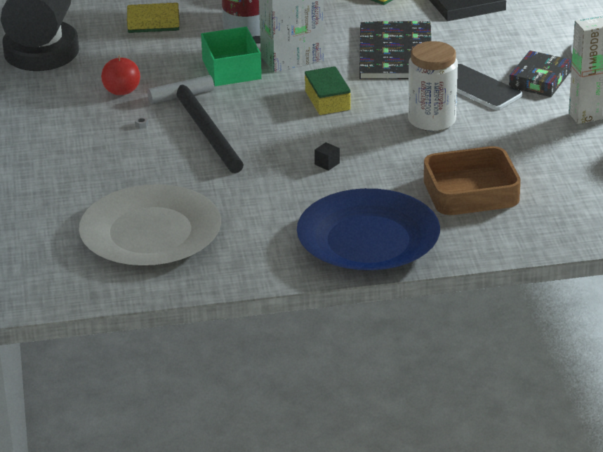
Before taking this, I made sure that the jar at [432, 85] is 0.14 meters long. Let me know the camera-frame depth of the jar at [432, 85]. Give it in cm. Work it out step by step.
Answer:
True size: about 14.0 cm (your figure)
Opposite edges: (433, 41), (433, 130)
Size in the image = 130 - 41 = 89 px
Focal length: about 1940 px
Depth = focal length * true size / size in the image = 1940 * 14.0 / 89 = 305.2 cm
